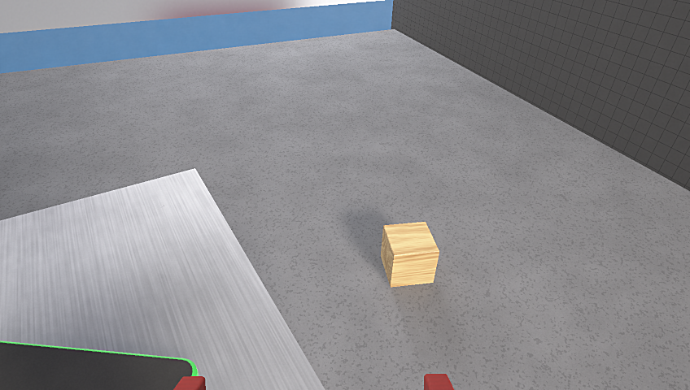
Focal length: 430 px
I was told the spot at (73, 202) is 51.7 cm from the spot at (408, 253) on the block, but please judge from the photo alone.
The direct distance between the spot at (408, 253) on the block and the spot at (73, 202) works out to 28 cm.
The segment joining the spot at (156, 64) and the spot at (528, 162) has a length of 51.8 cm.
